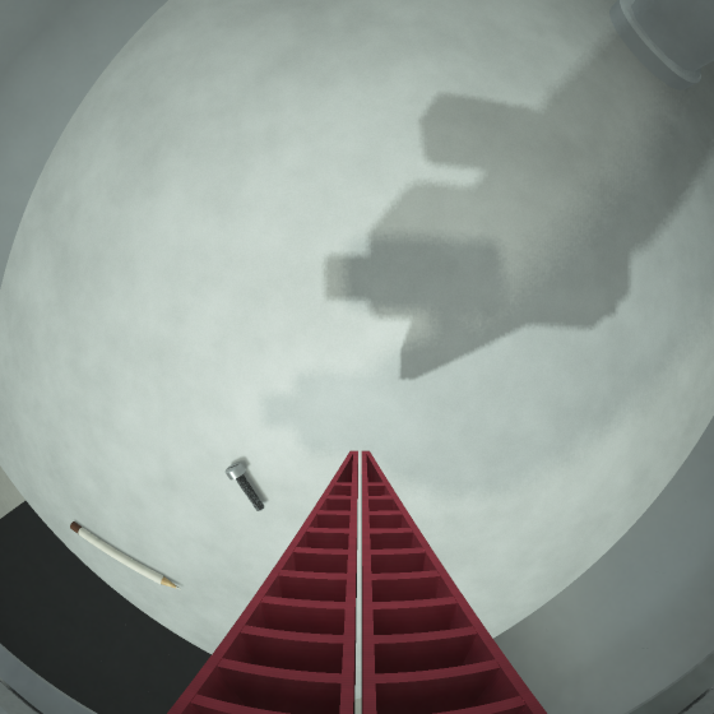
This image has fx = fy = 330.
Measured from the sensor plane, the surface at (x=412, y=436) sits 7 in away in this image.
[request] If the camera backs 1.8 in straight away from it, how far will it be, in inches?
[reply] 8.8 in.
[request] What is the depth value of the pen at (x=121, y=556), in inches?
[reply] Around 8.4 in.
